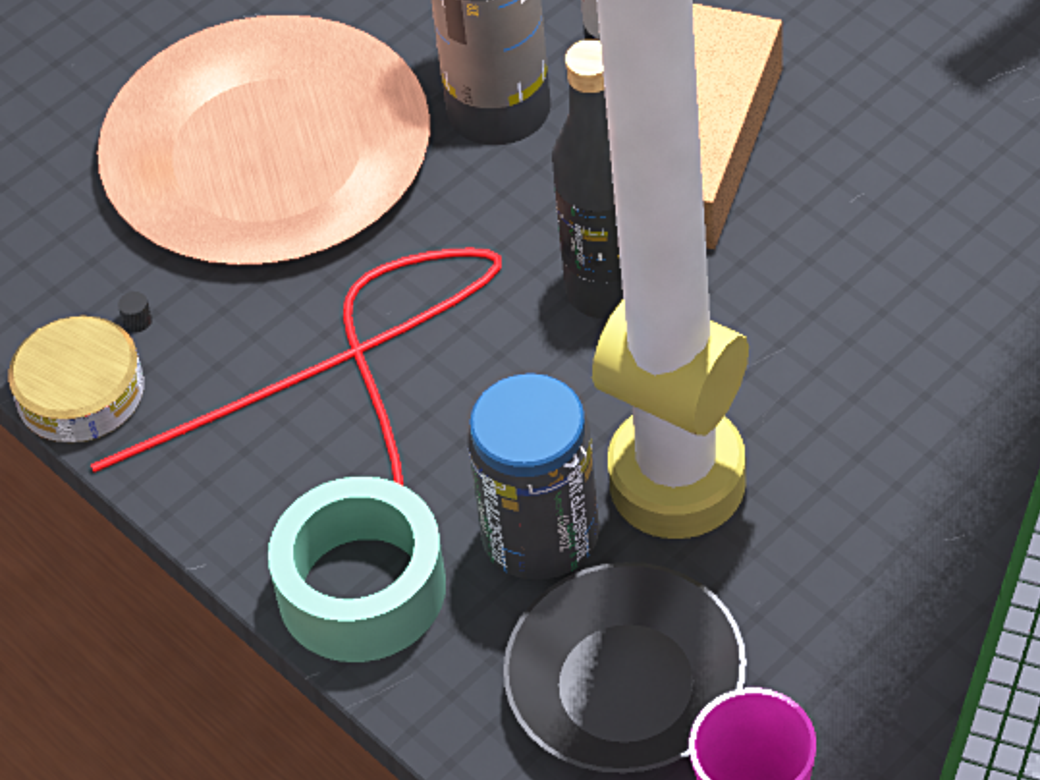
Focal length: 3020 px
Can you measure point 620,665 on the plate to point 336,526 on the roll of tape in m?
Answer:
~0.21 metres
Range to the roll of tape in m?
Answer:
~1.93 metres
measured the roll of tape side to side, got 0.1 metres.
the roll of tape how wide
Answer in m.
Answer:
0.1 metres
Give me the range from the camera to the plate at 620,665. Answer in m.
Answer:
~1.82 metres
